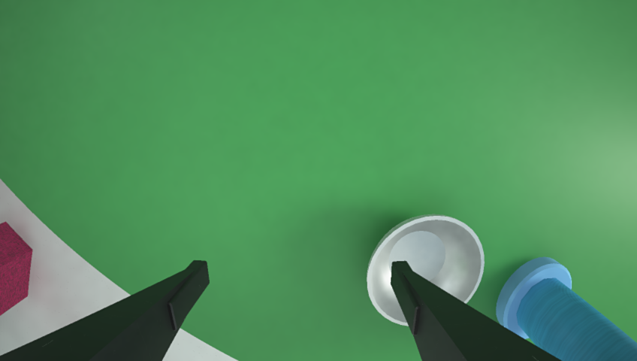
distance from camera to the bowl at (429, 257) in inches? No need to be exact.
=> about 10 inches
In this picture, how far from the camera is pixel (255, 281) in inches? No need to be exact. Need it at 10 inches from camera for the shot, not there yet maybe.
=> about 11 inches
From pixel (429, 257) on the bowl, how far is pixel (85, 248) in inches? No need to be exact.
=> about 13 inches
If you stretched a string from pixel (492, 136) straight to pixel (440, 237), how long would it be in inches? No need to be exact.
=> about 4 inches
